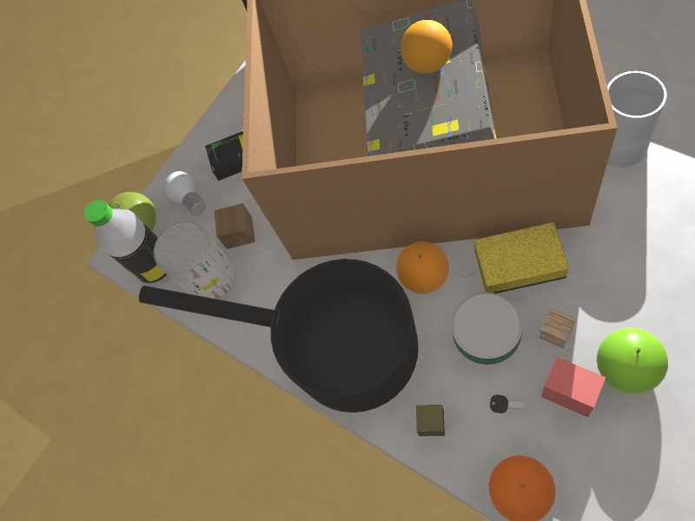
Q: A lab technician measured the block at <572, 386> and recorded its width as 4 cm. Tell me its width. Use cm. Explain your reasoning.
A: True size = 4.0 cm, as given
Answer: 4.0 cm
